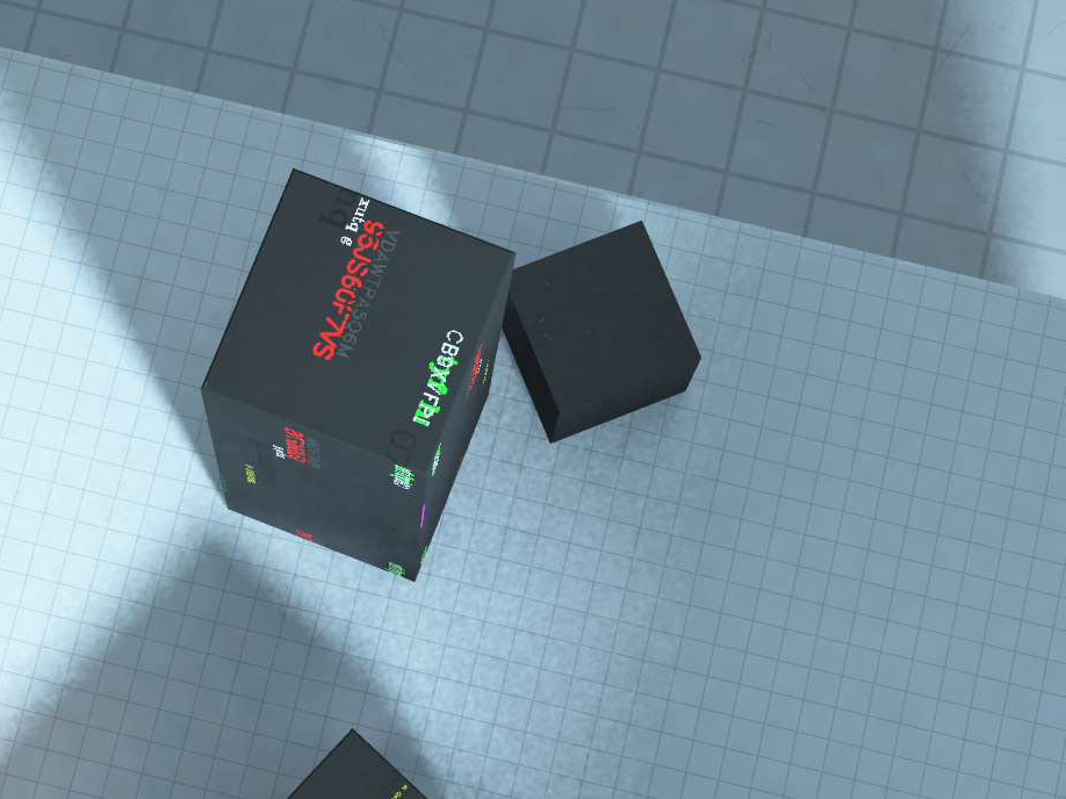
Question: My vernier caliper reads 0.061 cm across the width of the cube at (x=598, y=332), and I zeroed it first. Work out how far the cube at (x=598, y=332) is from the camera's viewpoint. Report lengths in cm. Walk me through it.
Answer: 0.061 cm can't be right, so I'll go by the picture.
Physical size ≈ 6.1 cm
Endpoints: (517, 362), (676, 300)
Size in pixels = √((676 - 517)² + (362 - 300)²) = 171 px
Focal length ≈ 3040 px
Distance from the camera = focal length × physical size / size in pixels = 3040 × 6.1 / 171 = 108.4 cm
